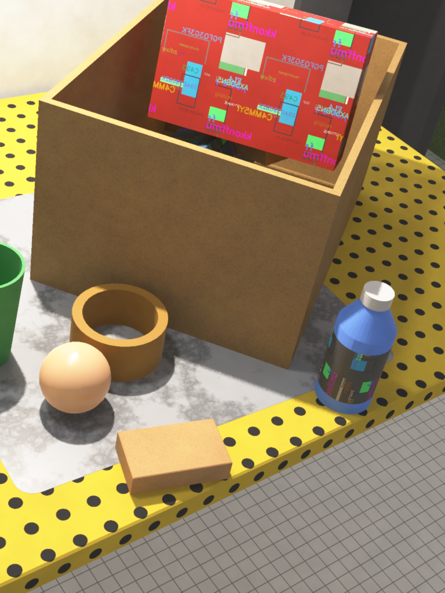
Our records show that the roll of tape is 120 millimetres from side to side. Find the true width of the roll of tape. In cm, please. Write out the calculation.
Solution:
Actual span ≈ 12.0 cm (as stated)
So the width is 12.0 cm.
